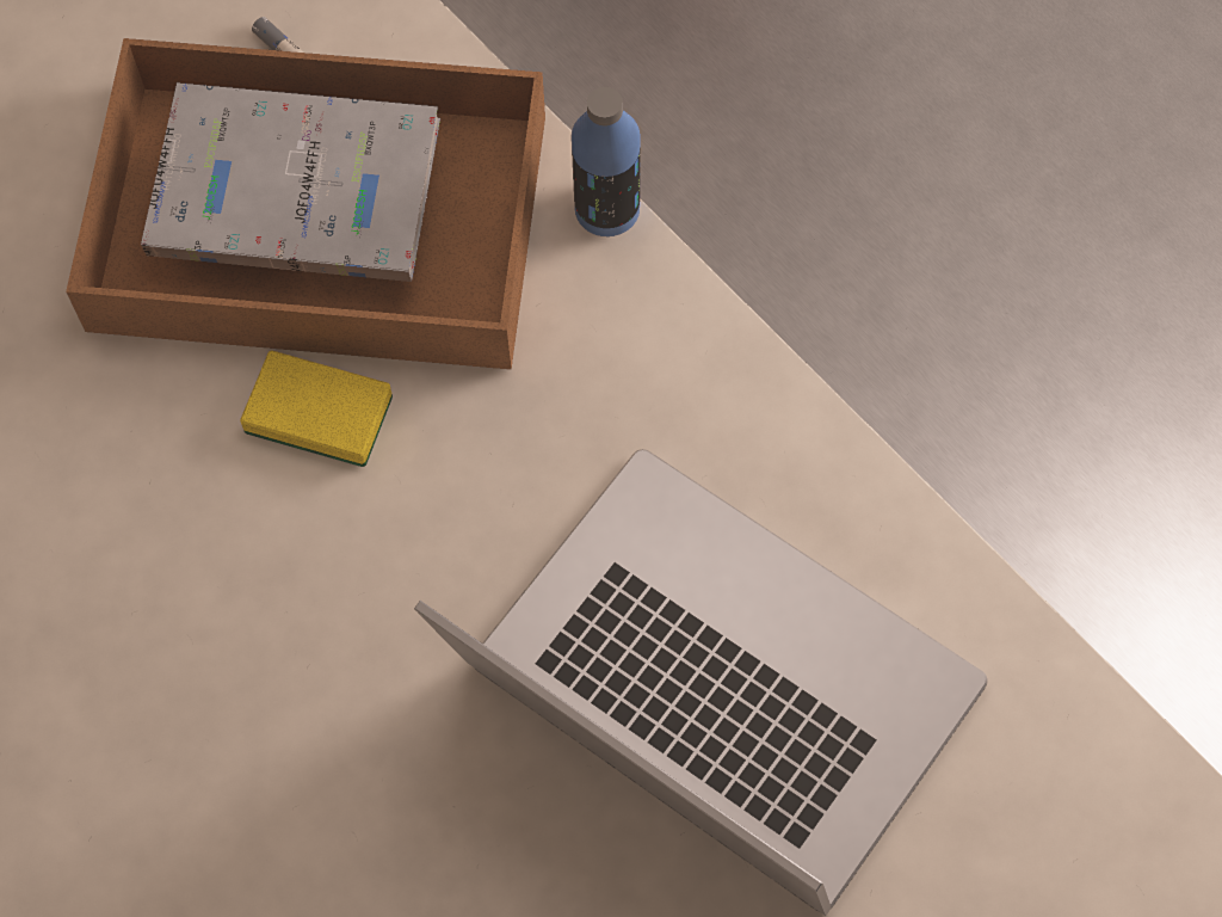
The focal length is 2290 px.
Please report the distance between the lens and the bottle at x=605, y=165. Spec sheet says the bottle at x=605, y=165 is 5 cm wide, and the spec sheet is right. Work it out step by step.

Real size ~ 5.0 cm (given)
Edge pixels: (573, 161), (639, 161)
Size in pixels = 639 - 573 = 66 px
Depth = focal length * real size / size in pixels = 2290 * 5.0 / 66 = 173.5 cm
